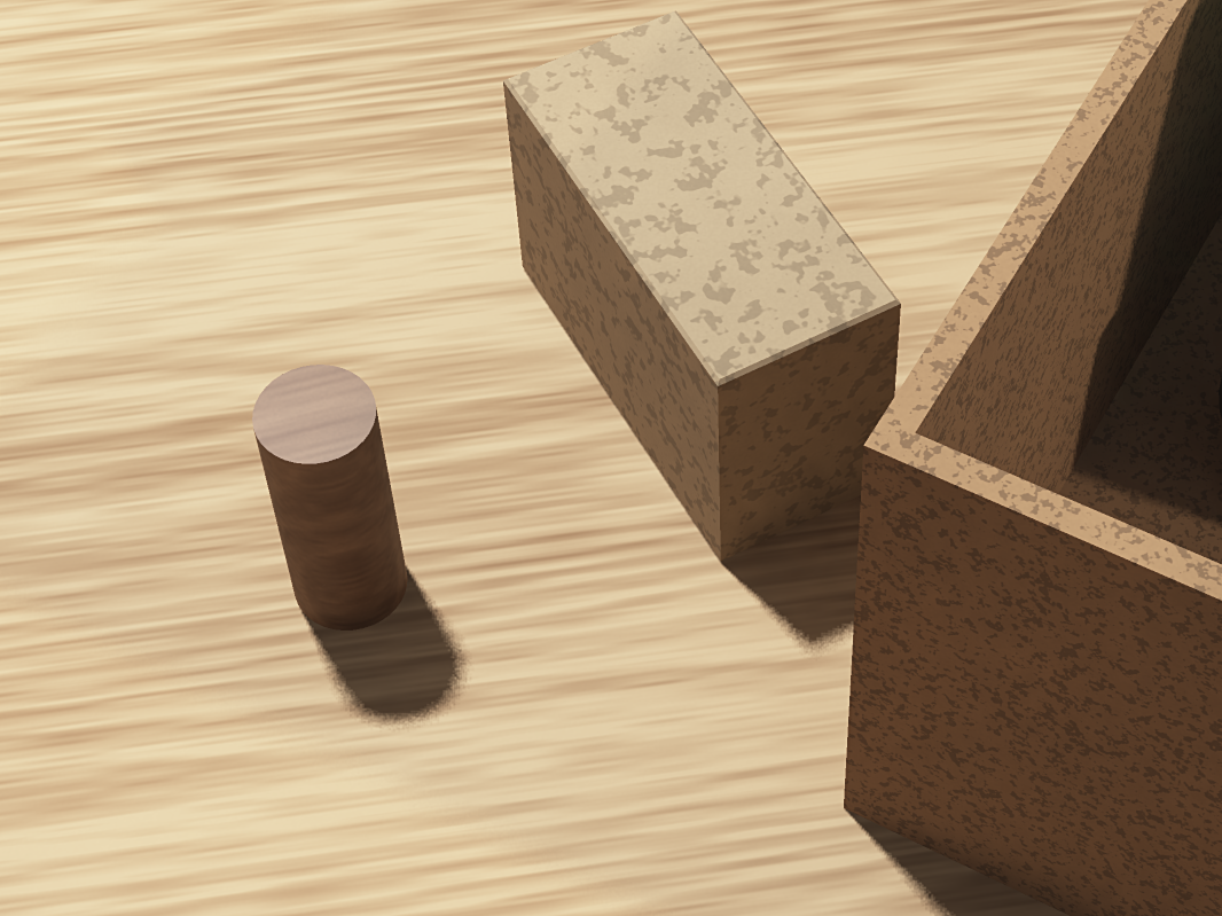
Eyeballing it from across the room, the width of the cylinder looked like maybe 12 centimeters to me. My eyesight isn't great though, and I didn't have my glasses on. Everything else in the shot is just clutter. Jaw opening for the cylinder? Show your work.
Depth ≈ 53.3 cm
Endpoints: (274, 509), (390, 486)
Size in the image = √((390 - 274)² + (509 - 486)²) = 118 px
Focal length ≈ 2770 px
Physical size = depth × size in the image / focal length = 53.3 × 118 / 2770 = 2.3 cm
